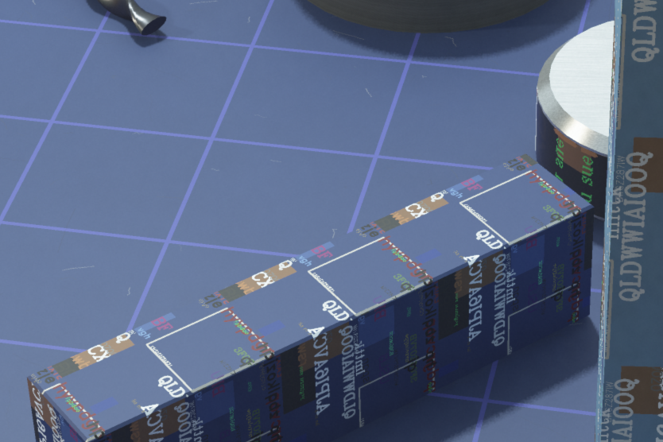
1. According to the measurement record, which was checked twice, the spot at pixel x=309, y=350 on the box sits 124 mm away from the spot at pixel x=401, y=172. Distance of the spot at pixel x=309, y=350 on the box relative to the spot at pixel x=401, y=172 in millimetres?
124 mm
